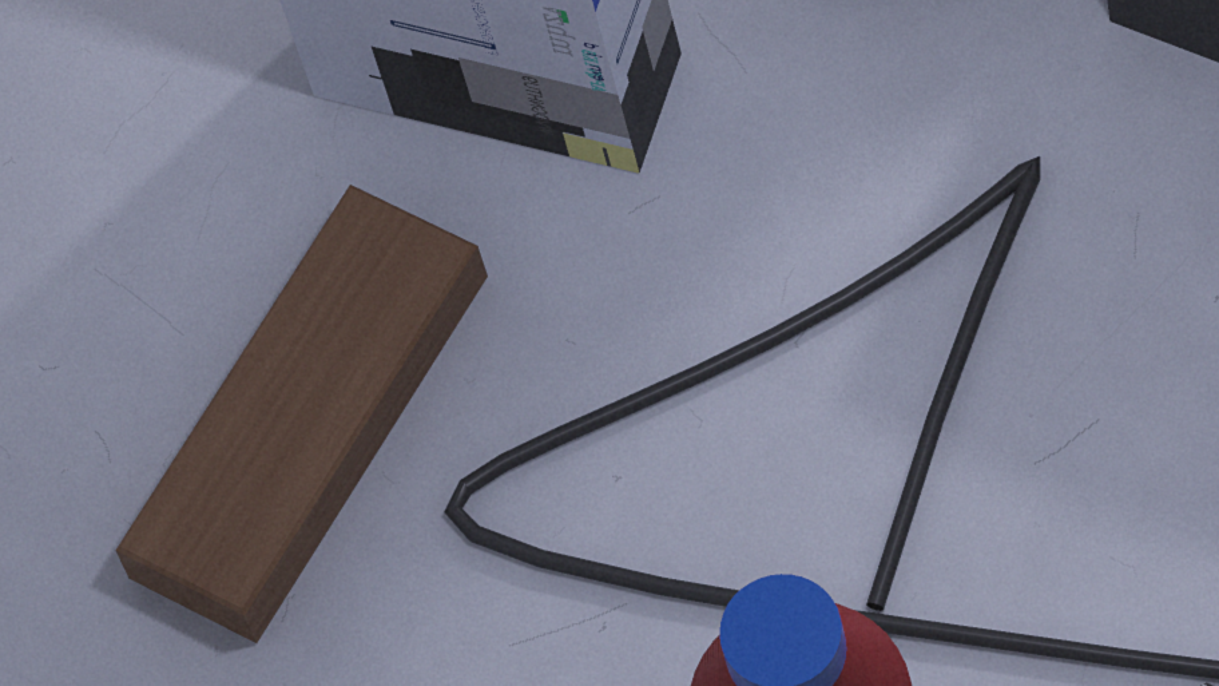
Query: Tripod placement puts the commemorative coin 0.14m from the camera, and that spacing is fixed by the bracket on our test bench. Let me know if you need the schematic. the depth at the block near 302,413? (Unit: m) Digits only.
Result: 1.9
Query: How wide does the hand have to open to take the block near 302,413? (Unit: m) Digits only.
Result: 0.05
